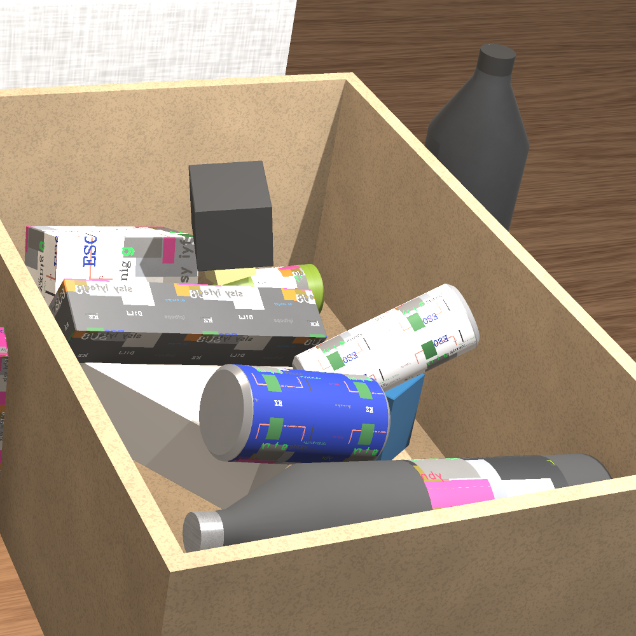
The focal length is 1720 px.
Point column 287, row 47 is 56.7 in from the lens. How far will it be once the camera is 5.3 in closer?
It works out to 51.4 in.

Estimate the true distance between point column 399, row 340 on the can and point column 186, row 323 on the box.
I get 4.6 in.

